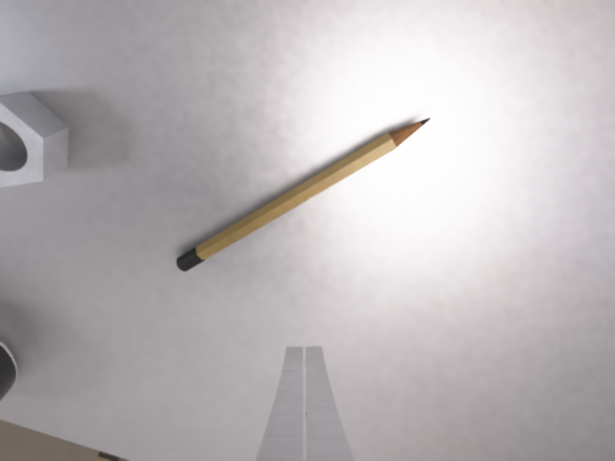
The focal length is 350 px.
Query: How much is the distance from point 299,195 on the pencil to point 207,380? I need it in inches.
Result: around 6 inches
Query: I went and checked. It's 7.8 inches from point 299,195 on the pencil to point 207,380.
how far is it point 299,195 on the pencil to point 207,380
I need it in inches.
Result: 7.8 inches
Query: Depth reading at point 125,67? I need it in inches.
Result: around 6.9 inches
